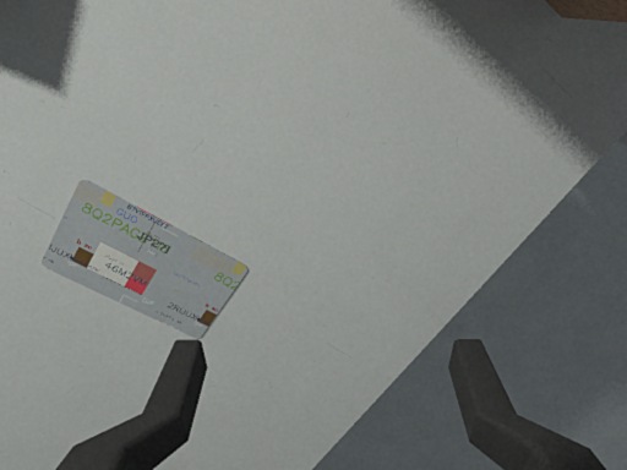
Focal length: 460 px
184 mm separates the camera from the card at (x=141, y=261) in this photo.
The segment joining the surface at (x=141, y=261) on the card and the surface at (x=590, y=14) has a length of 173 mm.
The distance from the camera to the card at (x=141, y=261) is 184 mm.
